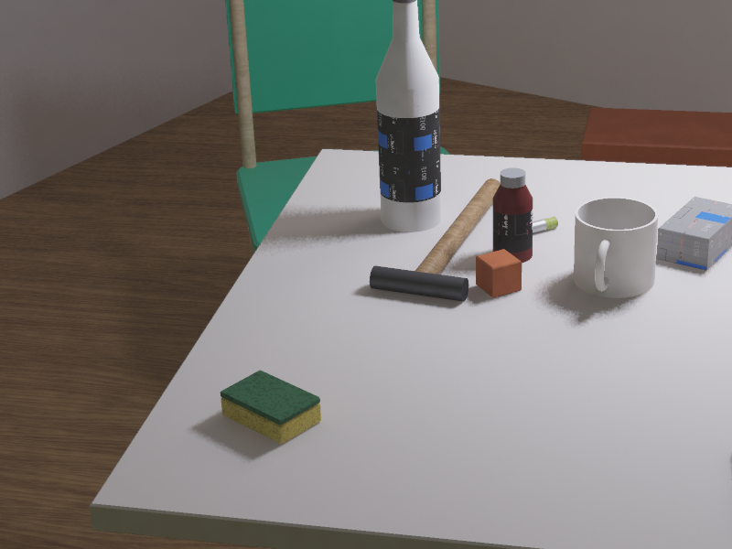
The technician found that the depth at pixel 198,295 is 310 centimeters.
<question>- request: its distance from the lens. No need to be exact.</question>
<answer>310 centimeters</answer>
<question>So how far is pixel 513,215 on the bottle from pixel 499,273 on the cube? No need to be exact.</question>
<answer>8 centimeters</answer>
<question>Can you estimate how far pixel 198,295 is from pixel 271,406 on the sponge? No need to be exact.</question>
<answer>186 centimeters</answer>
